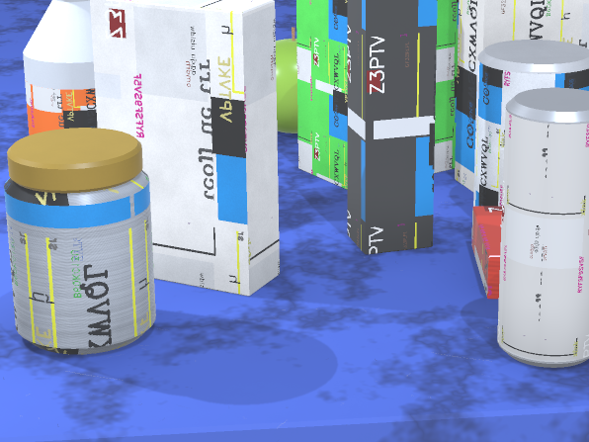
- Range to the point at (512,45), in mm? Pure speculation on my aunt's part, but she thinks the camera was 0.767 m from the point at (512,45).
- 937 millimeters
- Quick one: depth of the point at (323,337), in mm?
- 789 millimeters
